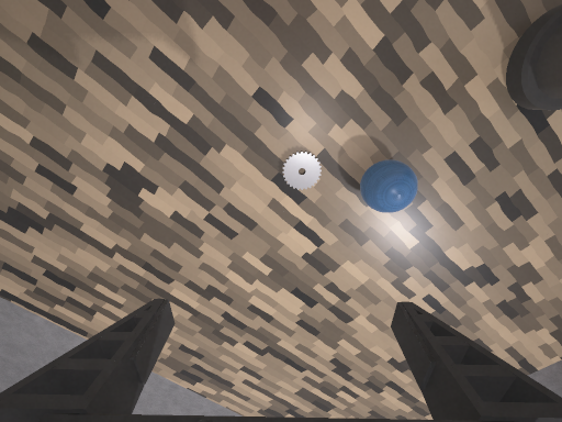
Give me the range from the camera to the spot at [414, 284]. 34.5 centimeters
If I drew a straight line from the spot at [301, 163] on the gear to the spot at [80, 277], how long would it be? 36 centimeters
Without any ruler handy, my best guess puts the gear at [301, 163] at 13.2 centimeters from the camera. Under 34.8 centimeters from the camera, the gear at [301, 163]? Yes
